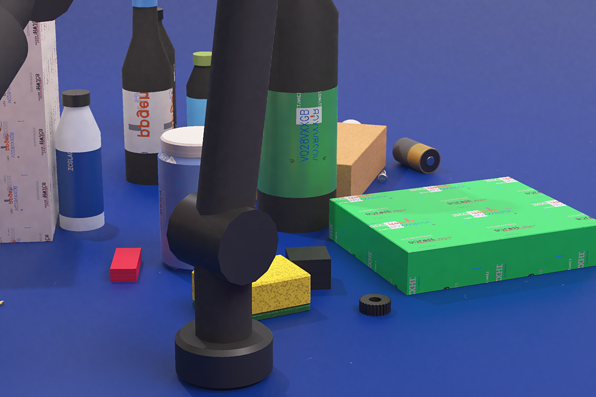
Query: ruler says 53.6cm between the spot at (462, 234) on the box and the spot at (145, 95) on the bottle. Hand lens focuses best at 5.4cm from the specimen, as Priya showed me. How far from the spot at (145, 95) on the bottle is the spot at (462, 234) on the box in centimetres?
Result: 53.6
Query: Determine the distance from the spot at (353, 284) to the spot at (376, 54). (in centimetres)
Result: 135.1
